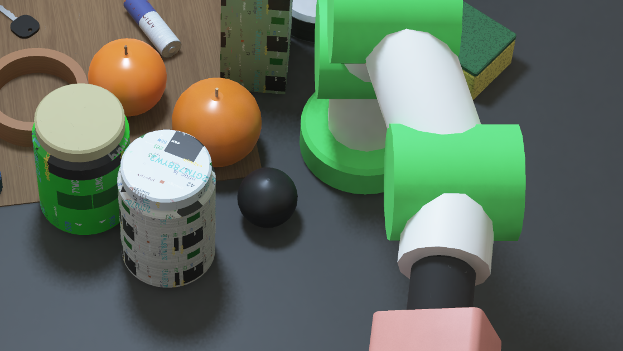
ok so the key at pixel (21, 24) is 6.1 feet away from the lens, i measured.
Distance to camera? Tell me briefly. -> 6.1 feet.
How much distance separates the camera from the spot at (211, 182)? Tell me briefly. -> Depth: 5.3 feet.
